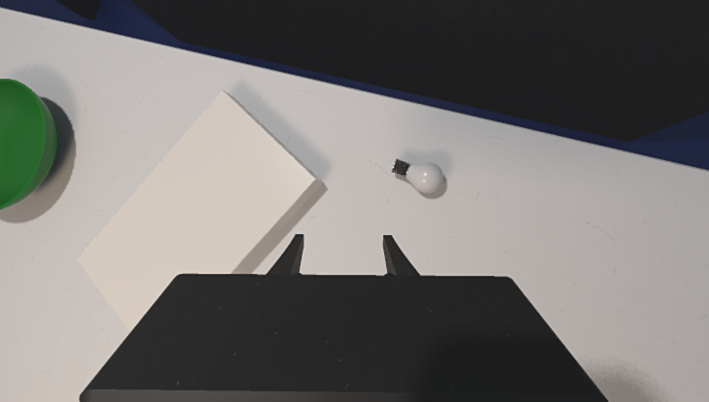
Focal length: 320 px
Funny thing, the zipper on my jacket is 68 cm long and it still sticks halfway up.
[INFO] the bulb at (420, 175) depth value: 26.3 cm
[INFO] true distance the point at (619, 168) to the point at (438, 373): 27.5 cm
